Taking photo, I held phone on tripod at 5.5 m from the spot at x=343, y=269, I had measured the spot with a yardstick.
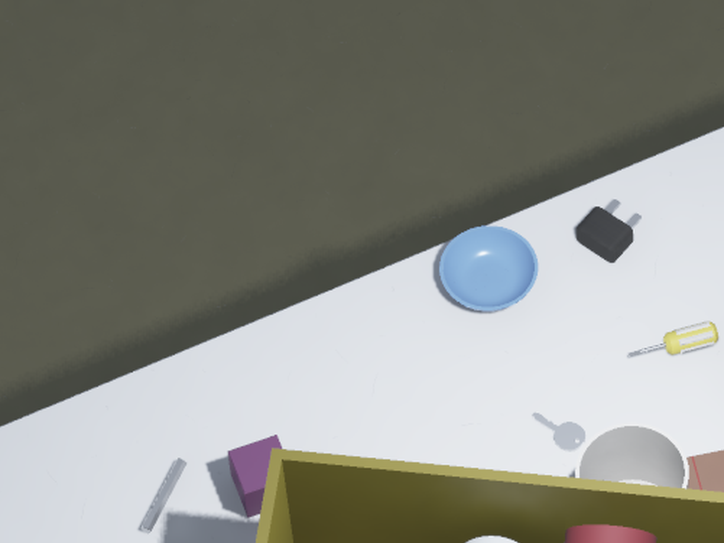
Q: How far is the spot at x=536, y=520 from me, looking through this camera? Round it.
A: The depth is 4.2 m.
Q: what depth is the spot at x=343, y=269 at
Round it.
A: It's 5.5 m away.
